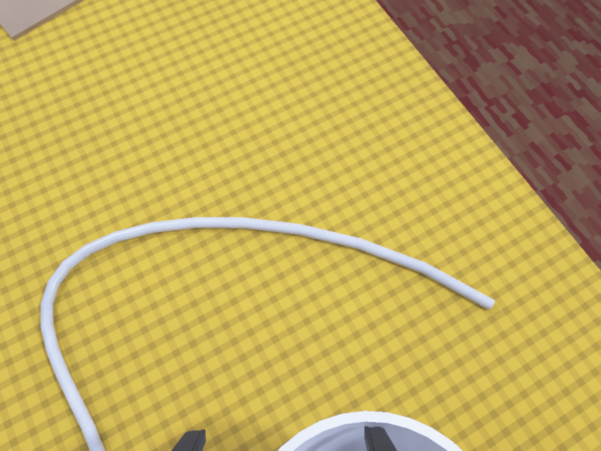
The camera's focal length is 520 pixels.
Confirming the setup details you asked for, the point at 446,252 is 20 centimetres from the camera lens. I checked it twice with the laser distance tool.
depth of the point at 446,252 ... 20 centimetres.
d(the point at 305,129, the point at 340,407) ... 11 centimetres.
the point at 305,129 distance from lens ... 22 centimetres.
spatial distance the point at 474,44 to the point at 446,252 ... 90 centimetres.
